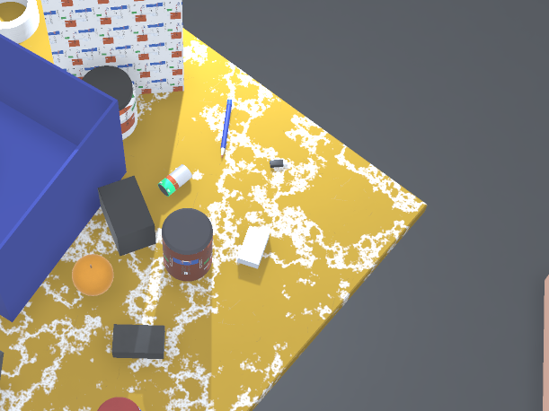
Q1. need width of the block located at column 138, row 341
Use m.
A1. Measured across, the block located at column 138, row 341 comes to 0.05 metres.

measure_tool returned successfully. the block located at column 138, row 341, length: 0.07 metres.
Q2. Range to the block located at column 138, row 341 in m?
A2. The block located at column 138, row 341 is at a depth of 1.58 metres.

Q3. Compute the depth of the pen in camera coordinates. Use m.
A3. The range from the camera to the pen is 1.75 metres.

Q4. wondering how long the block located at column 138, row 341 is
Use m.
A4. The span of the block located at column 138, row 341 along its longest direction is 0.07 metres.

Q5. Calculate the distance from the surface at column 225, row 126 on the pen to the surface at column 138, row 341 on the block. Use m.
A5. In the real scene, the surface at column 225, row 126 on the pen and the surface at column 138, row 341 on the block are separated by 0.37 metres, point to point.

